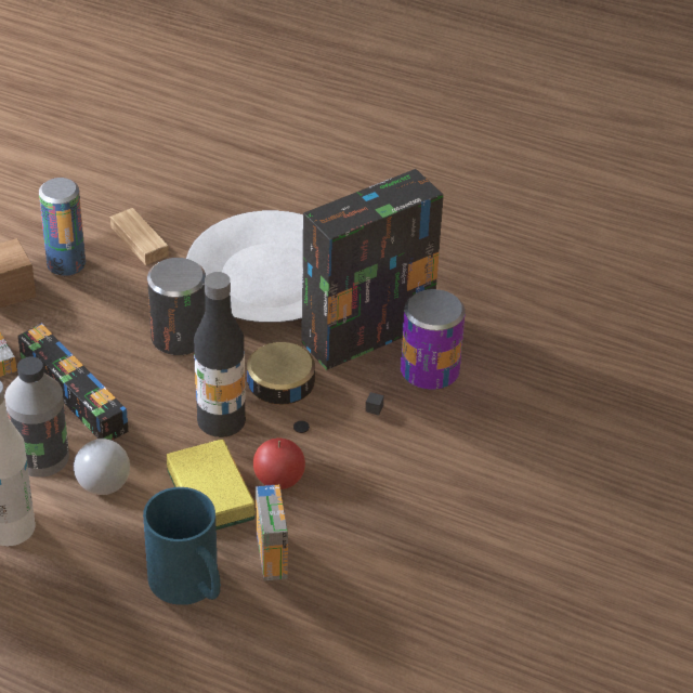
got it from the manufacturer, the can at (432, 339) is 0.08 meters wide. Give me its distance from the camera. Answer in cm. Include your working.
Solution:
True size = 8.0 cm, as given
Endpoints: (403, 337), (462, 341)
Apparent size = √((462 − 403)² + (341 − 337)²) = 59 px
Focal length ≈ 1890 px
Depth = focal length × true size ÷ apparent size = 1890 × 8.0 ÷ 59 = 256.3 cm
